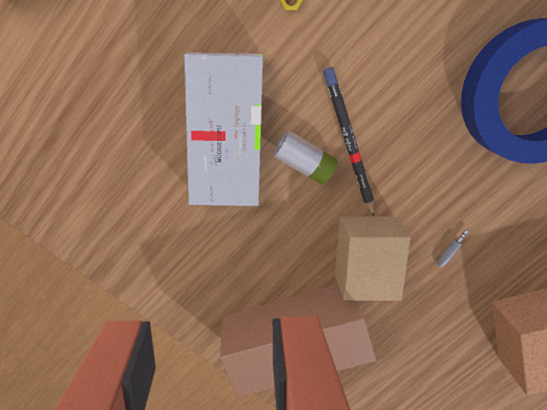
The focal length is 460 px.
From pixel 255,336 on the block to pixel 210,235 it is 10.3 cm.
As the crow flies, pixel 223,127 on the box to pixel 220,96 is 2.5 cm.
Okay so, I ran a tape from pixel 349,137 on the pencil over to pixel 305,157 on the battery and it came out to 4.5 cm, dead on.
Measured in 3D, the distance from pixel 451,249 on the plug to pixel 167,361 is 133.2 cm.
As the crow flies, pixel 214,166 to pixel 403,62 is 18.1 cm.
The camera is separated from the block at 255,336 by 42.3 cm.
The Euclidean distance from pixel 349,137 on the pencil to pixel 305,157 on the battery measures 4.5 cm.
